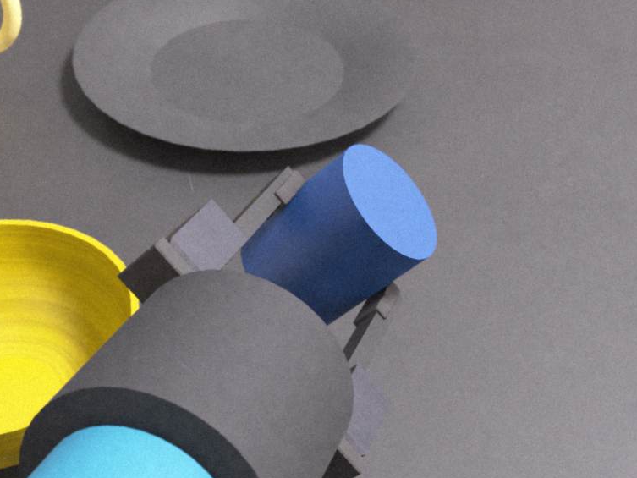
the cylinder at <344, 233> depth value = 36.4 centimetres.
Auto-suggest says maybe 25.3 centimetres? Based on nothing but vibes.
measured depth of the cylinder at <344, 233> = 36.4 centimetres.
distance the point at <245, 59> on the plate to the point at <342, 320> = 23.5 centimetres.
